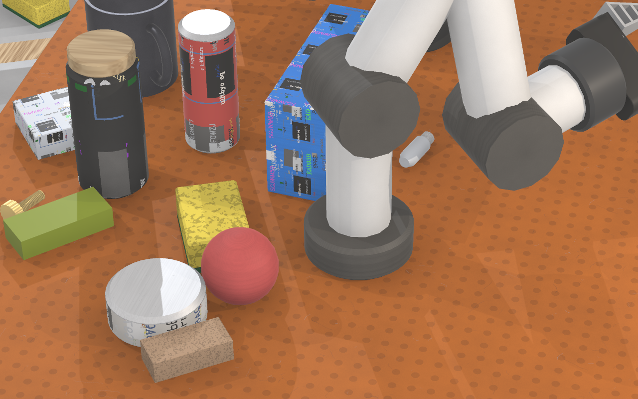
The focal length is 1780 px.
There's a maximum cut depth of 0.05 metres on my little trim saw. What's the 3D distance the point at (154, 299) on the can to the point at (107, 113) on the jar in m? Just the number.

0.2

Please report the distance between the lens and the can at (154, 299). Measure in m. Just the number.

1.49

